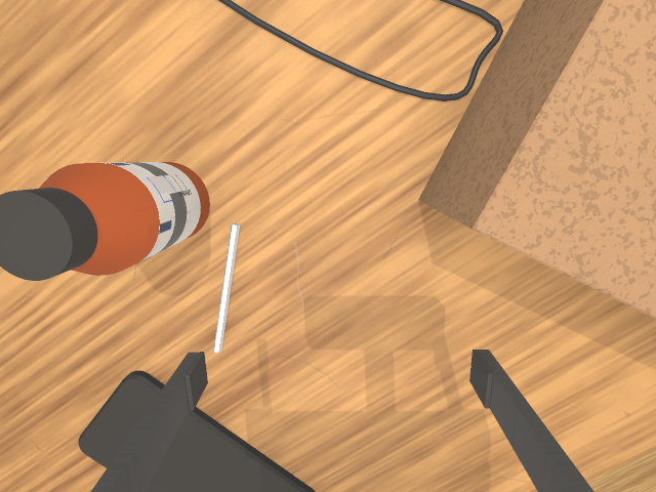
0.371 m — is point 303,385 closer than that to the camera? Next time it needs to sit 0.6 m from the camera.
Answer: yes
